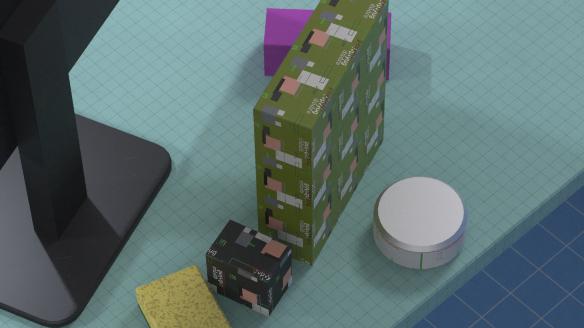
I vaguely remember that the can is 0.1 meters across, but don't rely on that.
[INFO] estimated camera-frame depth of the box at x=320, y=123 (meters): 1.69
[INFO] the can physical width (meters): 0.08
